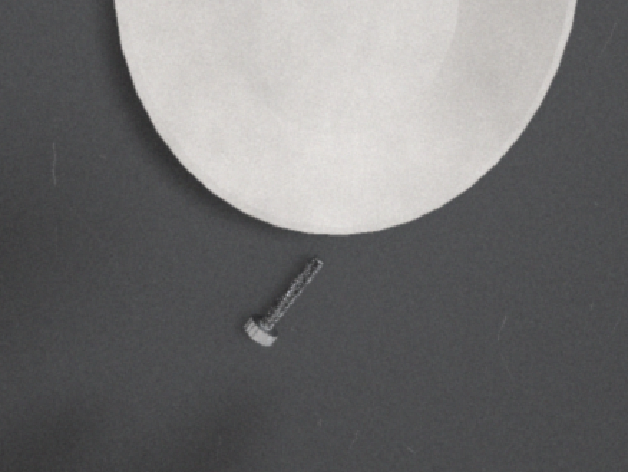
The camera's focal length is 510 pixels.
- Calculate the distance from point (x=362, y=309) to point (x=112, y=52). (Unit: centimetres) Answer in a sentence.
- Measured point to point, point (x=362, y=309) and point (x=112, y=52) are 14.3 cm apart.
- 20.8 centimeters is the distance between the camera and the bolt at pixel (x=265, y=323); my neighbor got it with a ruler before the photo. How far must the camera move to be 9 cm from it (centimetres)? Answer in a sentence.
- It works out to 11.8 cm.
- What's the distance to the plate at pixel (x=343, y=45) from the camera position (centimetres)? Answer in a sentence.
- The plate at pixel (x=343, y=45) has a depth from the camera of 17.7 cm.
